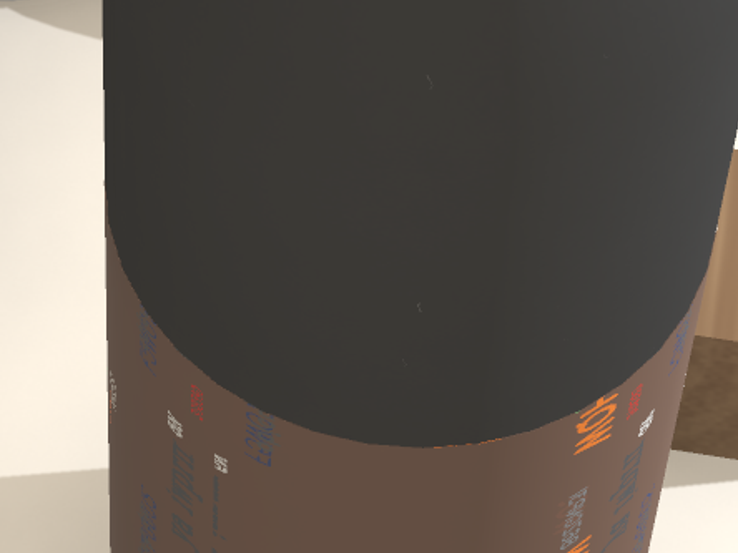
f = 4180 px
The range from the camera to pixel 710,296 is 0.727 m.
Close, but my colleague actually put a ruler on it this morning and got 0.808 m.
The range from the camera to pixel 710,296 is 0.808 m.
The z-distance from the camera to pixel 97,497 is 0.829 m.
